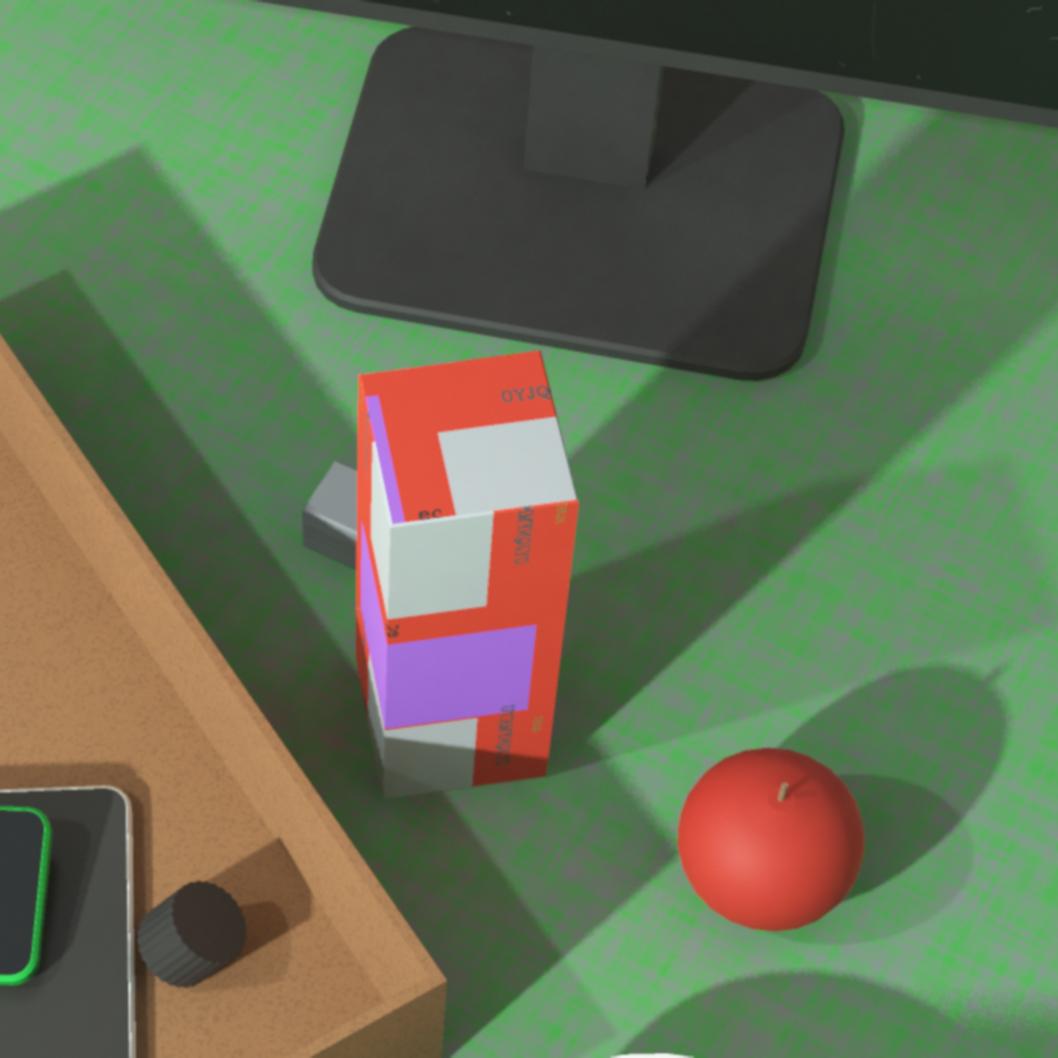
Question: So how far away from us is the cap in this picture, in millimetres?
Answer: Relative to the camera, the cap sits at a depth of 1103 mm.

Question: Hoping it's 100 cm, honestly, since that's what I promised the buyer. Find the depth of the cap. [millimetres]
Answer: The camera is separated from the cap by 1103 mm.

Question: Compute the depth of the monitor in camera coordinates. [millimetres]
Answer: The monitor sits 1323 mm from the camera.

